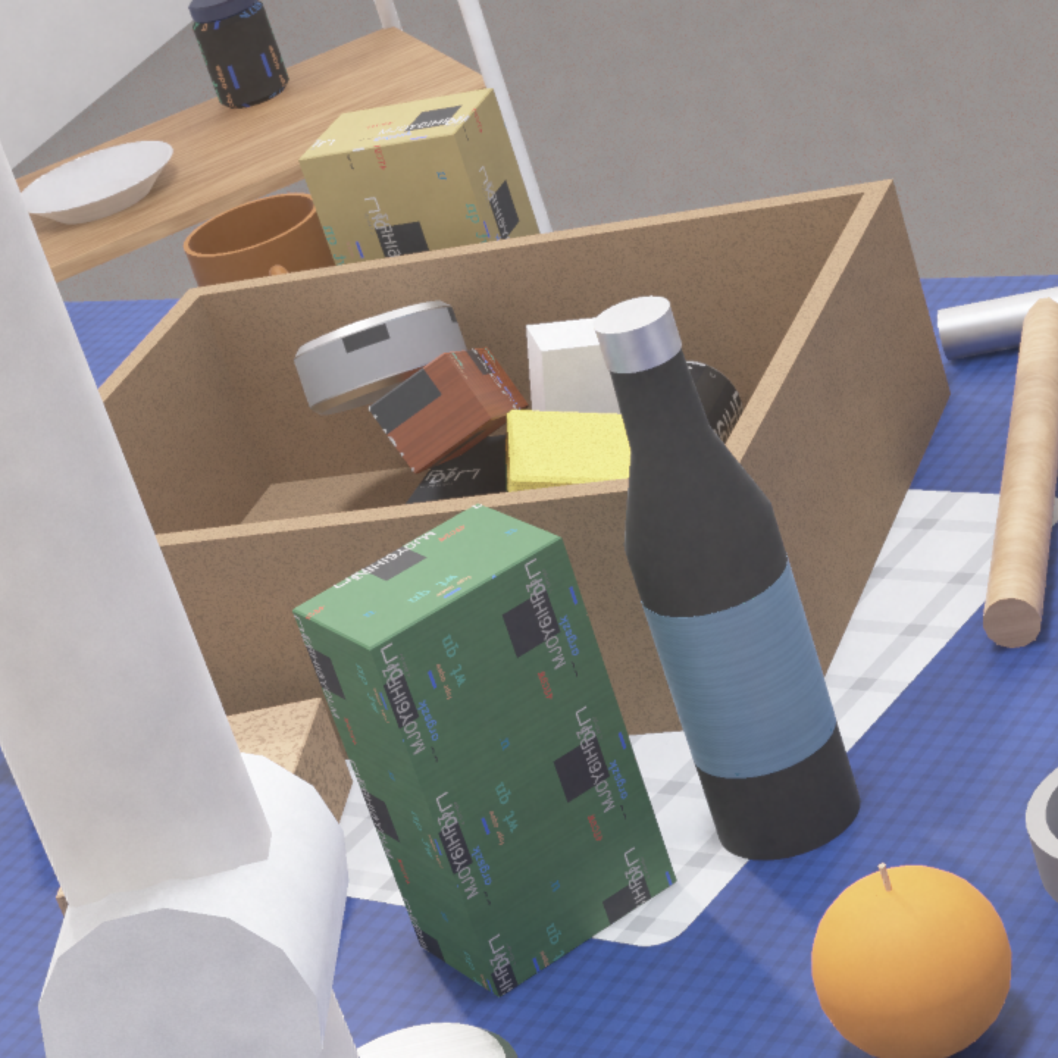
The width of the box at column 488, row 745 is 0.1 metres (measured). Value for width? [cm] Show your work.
Actual size ~ 10.0 cm (as stated)
No estimate is needed, so the answer is 10.0 cm.
